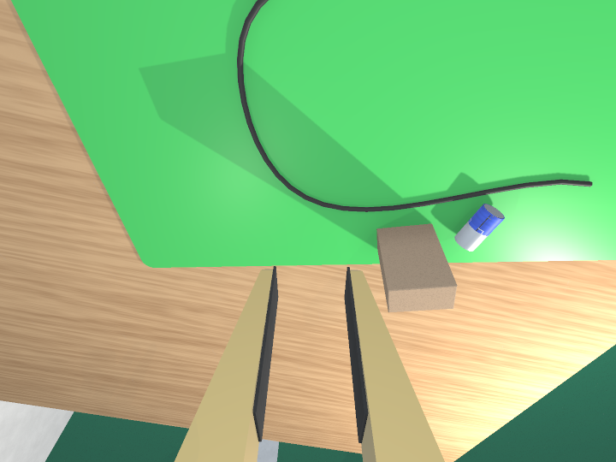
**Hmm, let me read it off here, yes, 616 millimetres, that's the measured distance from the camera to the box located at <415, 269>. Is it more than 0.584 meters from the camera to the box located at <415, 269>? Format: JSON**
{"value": true}

